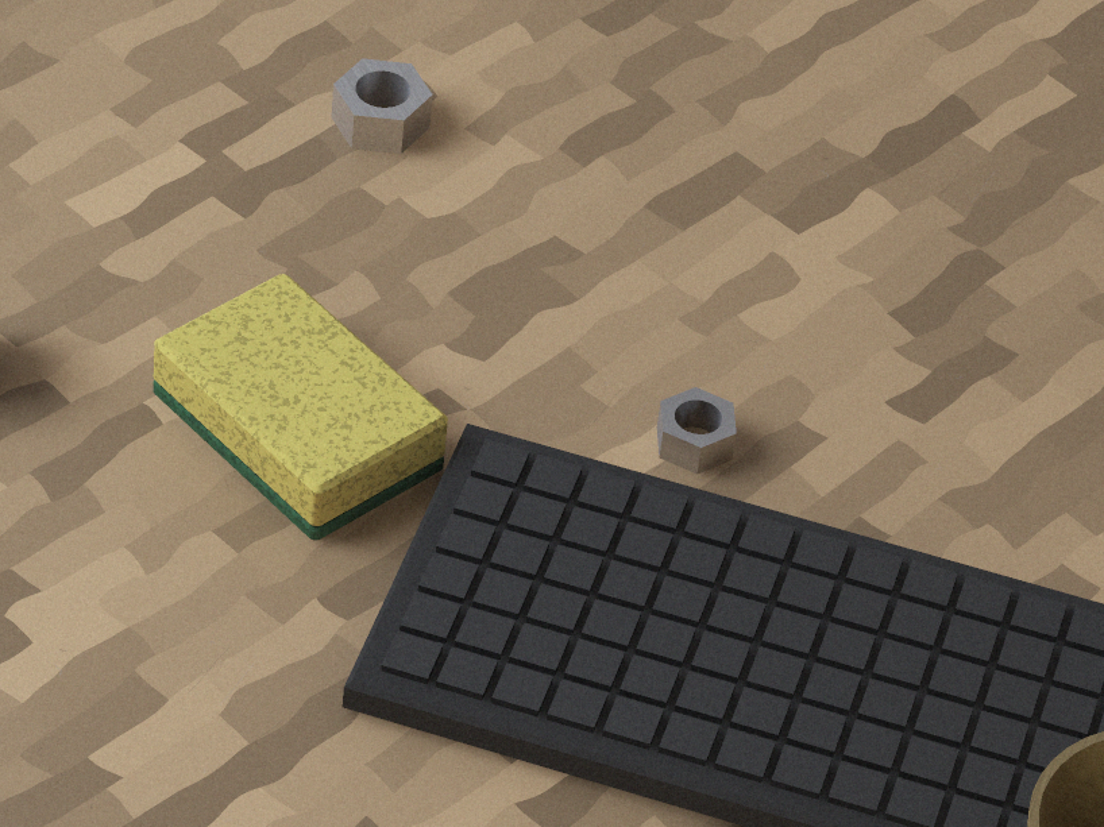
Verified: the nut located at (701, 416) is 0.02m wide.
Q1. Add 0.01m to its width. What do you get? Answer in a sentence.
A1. Going by the figure you gave, it's 0.03m.

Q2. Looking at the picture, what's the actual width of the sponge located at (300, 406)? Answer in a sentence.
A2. The sponge located at (300, 406) has a width of 0.05m.

